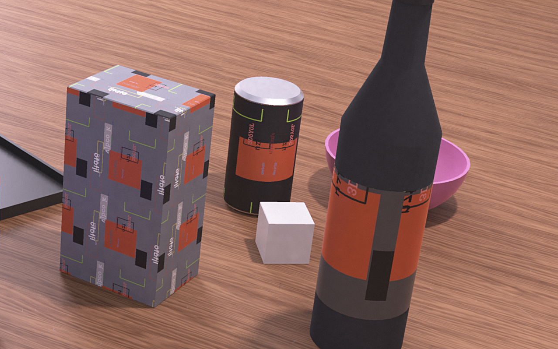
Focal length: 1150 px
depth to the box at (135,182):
899 millimetres
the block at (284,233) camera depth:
1011 millimetres
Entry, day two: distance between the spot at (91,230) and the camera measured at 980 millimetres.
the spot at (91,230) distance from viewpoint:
980 millimetres
